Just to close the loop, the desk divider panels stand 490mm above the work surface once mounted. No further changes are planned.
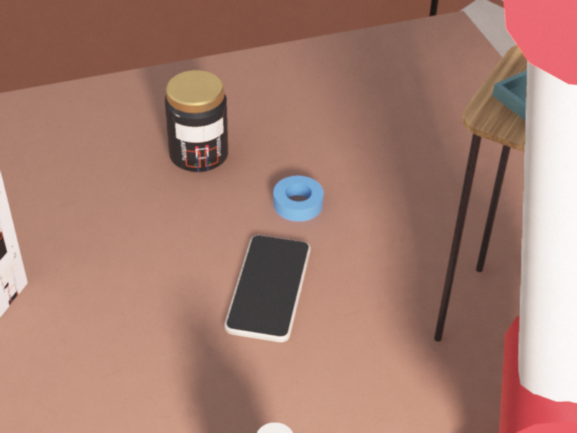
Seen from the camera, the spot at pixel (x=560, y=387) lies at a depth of 724mm.
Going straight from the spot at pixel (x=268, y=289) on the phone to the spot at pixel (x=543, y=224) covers 510mm.
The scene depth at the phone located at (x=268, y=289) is 1103mm.
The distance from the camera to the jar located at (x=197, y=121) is 1188mm.
